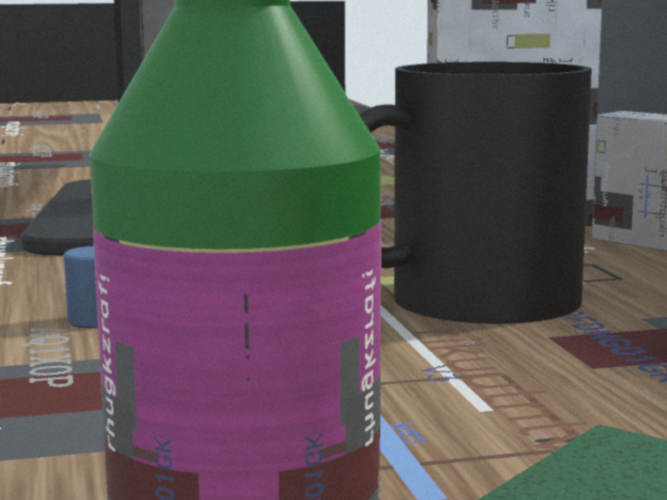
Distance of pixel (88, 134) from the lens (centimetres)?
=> 125.2 cm
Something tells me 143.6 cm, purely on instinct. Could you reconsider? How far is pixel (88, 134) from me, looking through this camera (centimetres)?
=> 125.2 cm
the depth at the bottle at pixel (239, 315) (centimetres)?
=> 25.8 cm
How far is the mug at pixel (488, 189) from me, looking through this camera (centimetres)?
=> 54.2 cm
